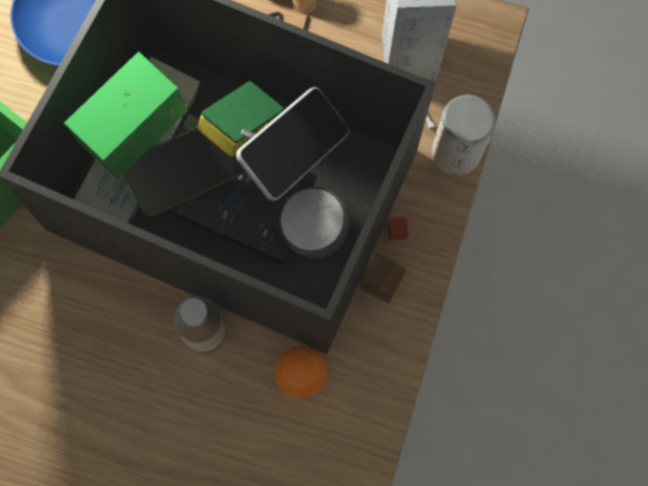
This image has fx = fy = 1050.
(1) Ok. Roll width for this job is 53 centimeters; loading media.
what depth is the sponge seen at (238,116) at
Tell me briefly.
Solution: 123 centimeters, roughly.
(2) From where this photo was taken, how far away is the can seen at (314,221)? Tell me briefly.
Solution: Somewhere near 128 centimeters.
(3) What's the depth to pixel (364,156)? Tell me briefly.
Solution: About 139 centimeters from the camera.
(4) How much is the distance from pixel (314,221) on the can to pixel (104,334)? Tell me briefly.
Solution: About 31 centimeters apart.
